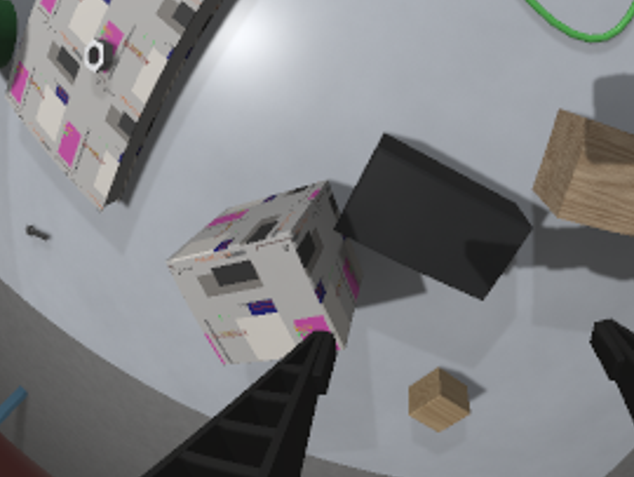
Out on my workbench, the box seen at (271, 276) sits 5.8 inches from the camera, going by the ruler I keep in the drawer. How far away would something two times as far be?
11.6 inches
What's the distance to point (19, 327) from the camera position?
about 72.9 inches
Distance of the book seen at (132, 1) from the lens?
about 6.4 inches
